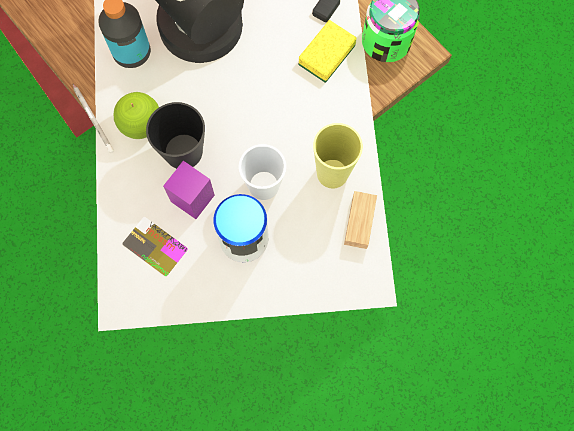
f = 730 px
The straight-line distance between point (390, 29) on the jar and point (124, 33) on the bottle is 39.8 centimeters.
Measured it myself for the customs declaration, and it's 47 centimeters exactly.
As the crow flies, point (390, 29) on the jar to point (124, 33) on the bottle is 47 centimeters.
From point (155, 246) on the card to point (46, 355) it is 123.4 centimeters.
